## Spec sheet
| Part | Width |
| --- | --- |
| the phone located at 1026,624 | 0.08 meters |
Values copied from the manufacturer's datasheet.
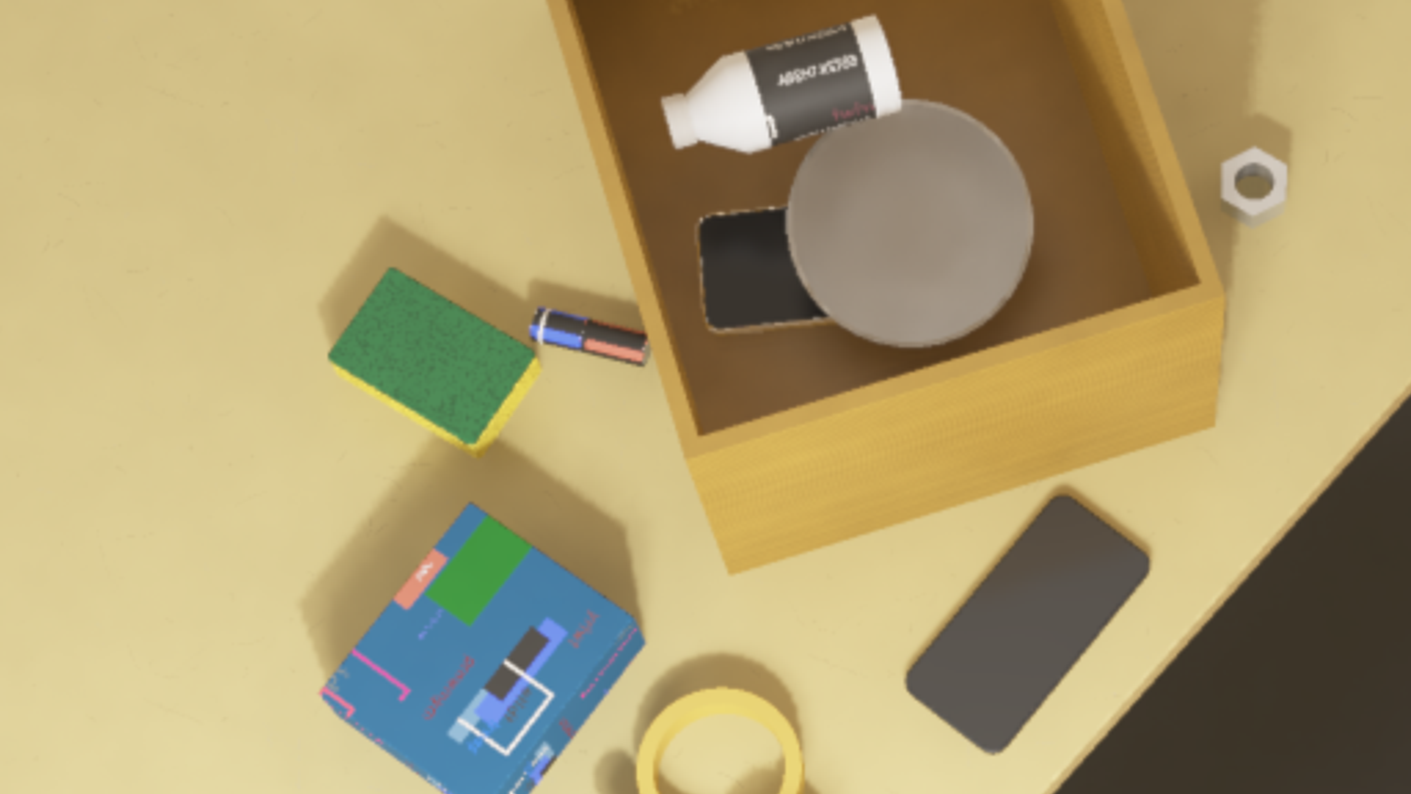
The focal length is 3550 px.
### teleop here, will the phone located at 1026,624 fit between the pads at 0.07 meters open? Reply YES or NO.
NO

